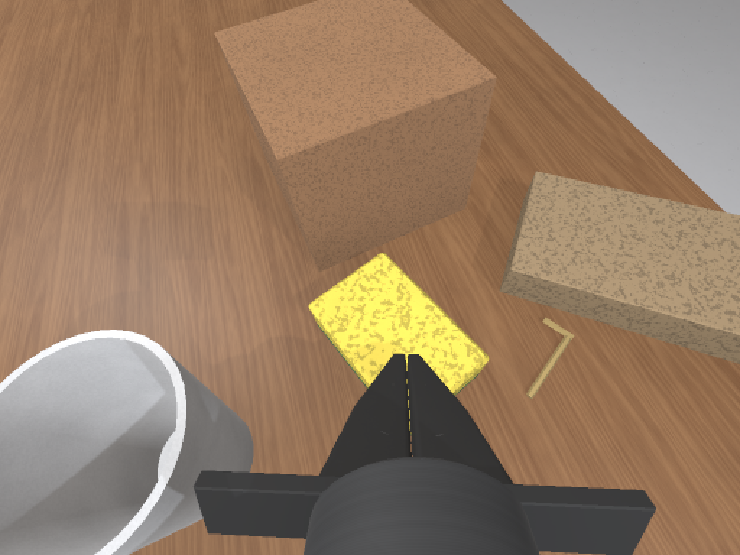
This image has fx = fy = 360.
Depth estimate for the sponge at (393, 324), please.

0.193 m from the camera.

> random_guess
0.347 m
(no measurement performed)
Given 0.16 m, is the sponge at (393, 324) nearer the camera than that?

no

